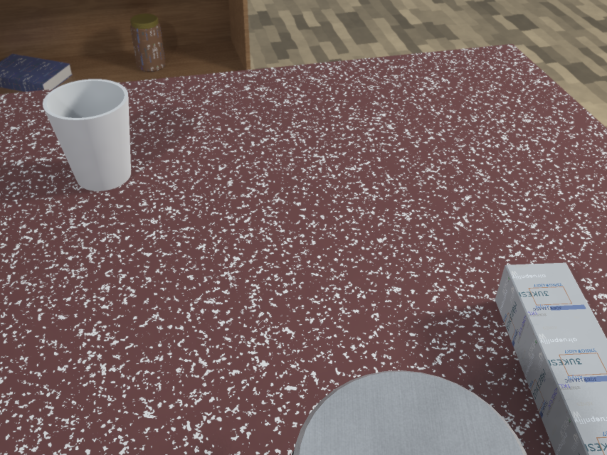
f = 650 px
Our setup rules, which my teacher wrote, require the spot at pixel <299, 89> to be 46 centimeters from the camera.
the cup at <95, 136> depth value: 52 centimeters
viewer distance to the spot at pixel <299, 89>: 71 centimeters
